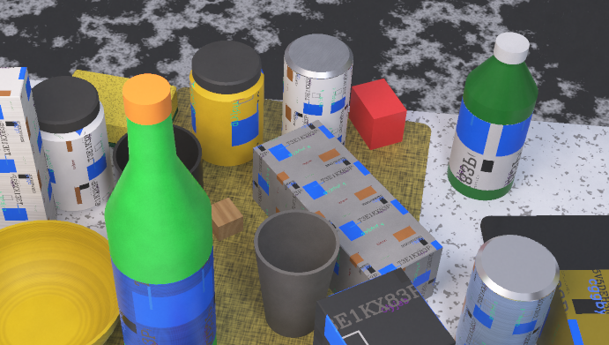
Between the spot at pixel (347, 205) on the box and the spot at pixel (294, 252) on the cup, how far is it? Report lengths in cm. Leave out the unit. 6.5
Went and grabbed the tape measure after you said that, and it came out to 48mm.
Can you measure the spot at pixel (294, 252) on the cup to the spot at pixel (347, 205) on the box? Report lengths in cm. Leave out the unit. 4.8
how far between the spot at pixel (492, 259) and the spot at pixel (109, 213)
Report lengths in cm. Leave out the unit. 22.1
